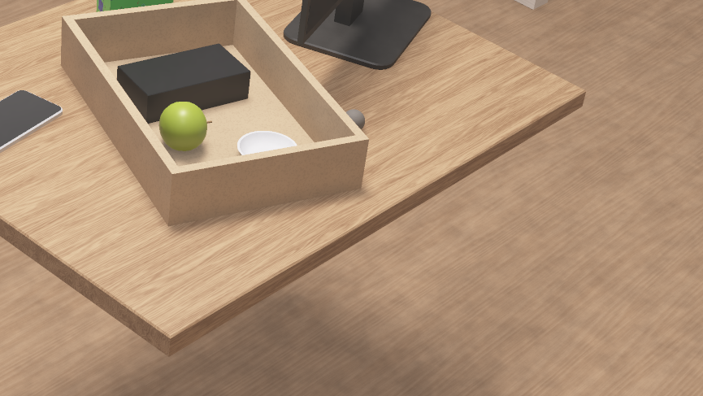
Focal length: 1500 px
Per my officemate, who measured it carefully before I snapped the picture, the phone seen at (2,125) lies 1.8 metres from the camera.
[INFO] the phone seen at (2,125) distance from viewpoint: 1.8 metres
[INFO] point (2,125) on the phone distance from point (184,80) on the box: 0.23 metres
